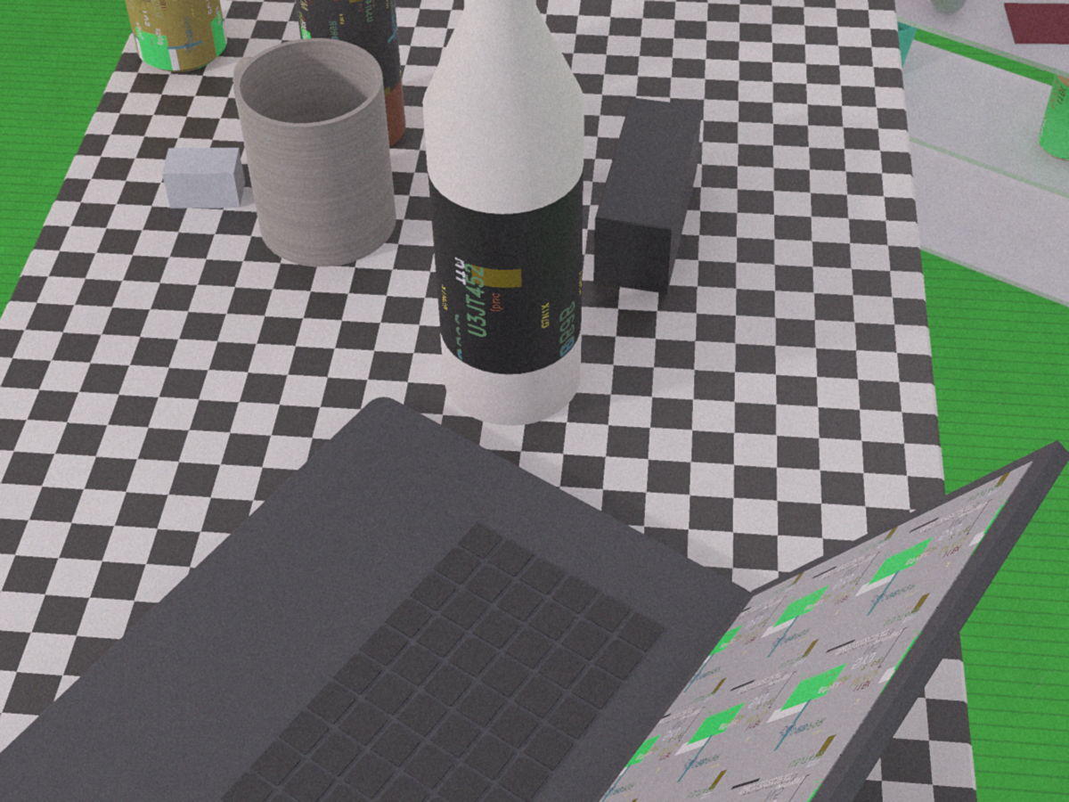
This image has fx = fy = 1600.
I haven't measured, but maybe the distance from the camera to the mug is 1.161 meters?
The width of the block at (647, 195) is 0.05 meters.
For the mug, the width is 0.081 meters.
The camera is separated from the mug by 0.893 meters.
